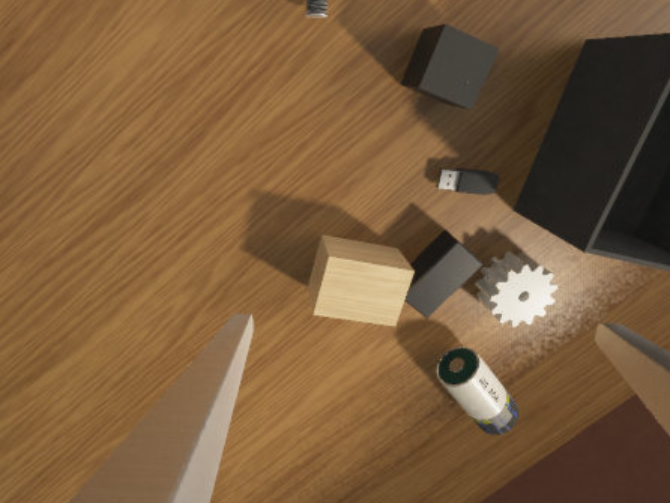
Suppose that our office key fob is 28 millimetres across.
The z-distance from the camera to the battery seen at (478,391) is 299 millimetres.
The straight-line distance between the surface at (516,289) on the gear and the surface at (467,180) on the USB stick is 81 millimetres.
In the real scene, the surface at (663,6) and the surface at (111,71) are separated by 314 millimetres, point to point.
